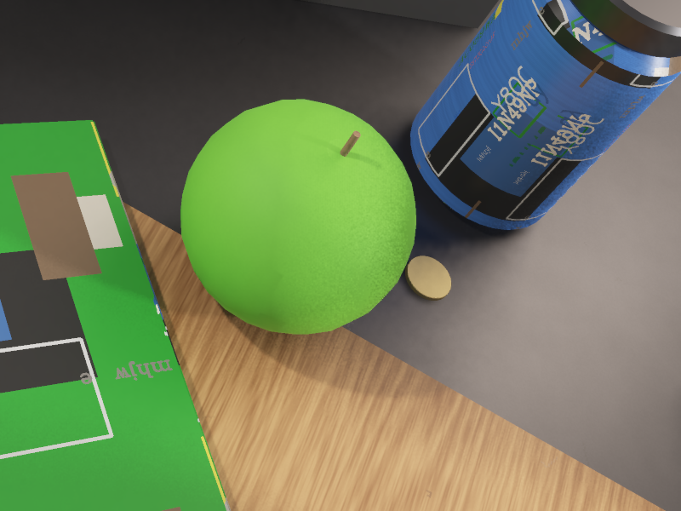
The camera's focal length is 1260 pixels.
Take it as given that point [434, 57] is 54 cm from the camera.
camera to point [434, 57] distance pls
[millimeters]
The stated value is 540 mm.
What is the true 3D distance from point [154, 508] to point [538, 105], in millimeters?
It comes to 191 mm.
